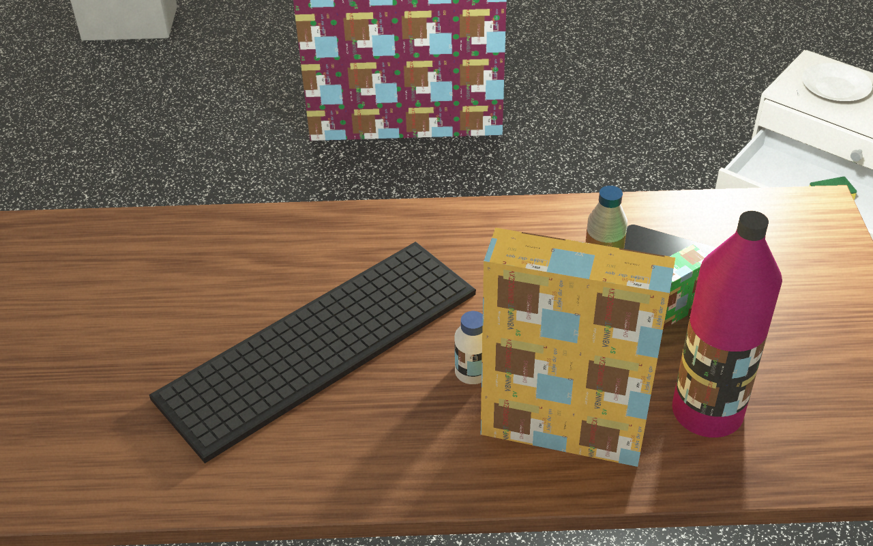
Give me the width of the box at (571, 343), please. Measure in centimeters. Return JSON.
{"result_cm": 19}
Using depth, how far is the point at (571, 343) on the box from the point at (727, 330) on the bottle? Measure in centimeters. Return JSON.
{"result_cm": 17.5}
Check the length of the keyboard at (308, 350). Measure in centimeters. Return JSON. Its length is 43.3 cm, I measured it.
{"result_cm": 43.3}
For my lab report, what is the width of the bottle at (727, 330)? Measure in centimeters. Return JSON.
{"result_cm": 8.5}
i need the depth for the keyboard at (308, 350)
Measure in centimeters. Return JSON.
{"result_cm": 142.1}
